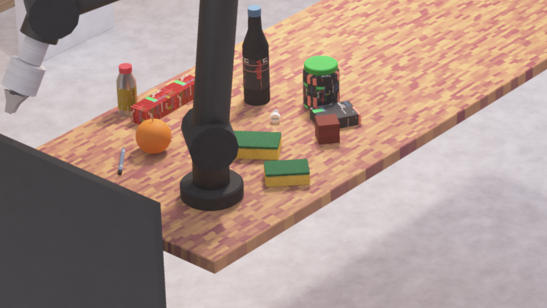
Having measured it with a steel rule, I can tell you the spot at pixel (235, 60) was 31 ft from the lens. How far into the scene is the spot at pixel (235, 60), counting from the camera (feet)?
31 ft
